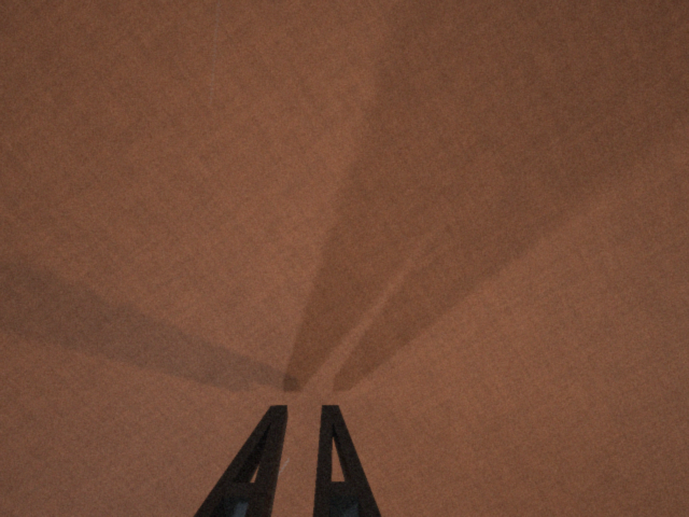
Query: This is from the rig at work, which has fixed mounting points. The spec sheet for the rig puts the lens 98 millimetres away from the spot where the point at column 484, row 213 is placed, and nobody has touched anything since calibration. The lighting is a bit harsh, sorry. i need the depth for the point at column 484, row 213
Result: Using the given value, 98 millimetres.
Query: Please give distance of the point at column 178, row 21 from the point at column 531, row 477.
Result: I get 182 millimetres.
